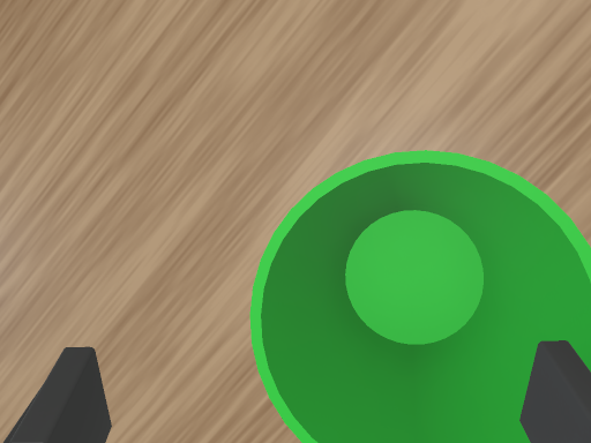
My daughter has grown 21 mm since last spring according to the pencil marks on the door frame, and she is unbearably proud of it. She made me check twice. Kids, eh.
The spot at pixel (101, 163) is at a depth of 244 mm.
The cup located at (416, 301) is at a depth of 214 mm.
